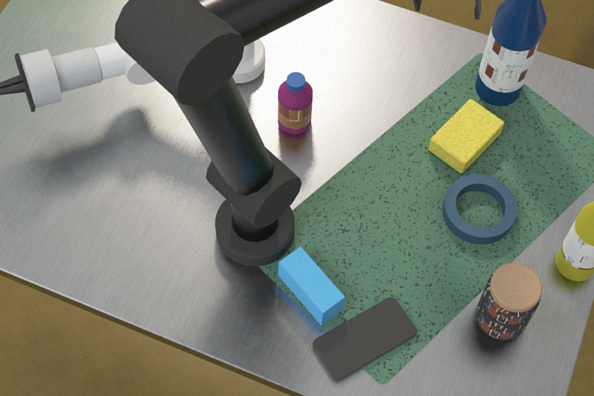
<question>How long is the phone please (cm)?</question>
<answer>~14 centimetres</answer>
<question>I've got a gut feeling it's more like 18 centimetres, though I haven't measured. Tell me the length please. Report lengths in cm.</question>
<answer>~14 centimetres</answer>
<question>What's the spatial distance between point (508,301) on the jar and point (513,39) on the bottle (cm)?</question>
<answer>~40 centimetres</answer>
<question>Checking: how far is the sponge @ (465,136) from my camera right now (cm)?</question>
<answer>~161 centimetres</answer>
